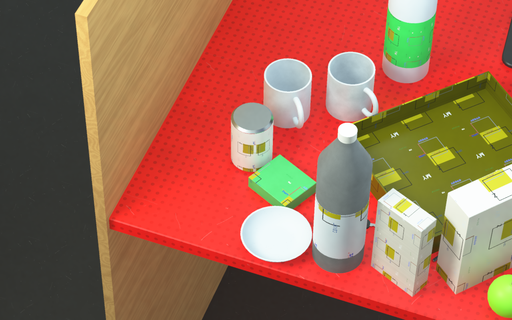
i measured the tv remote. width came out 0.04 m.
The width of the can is 0.07 m.
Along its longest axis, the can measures 0.13 m.
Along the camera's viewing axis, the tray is 2.87 m out.
